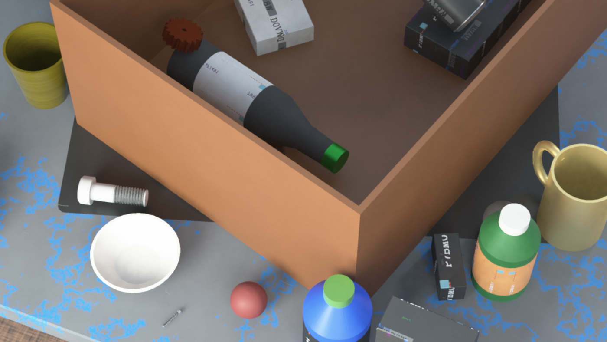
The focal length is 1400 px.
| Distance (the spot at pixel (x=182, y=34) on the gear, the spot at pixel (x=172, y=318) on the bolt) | 0.32 m |
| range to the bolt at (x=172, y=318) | 1.48 m |
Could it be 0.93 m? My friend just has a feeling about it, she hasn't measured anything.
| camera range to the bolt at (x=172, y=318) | 1.48 m |
